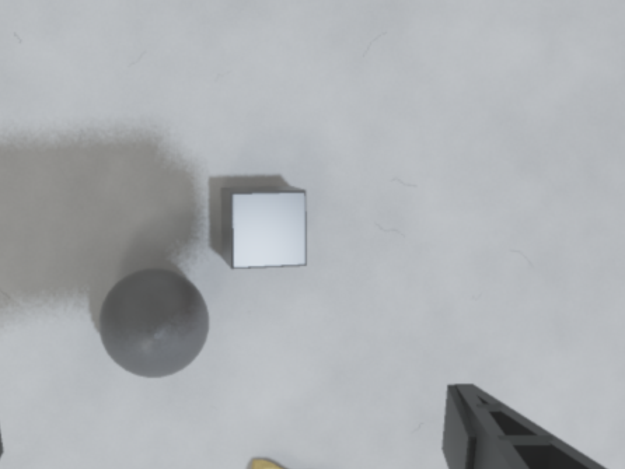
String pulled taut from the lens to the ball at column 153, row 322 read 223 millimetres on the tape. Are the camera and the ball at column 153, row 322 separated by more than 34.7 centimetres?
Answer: no
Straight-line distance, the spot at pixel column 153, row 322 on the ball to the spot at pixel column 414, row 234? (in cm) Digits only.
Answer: 10
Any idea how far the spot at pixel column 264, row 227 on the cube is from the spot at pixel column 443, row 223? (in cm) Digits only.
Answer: 7.2
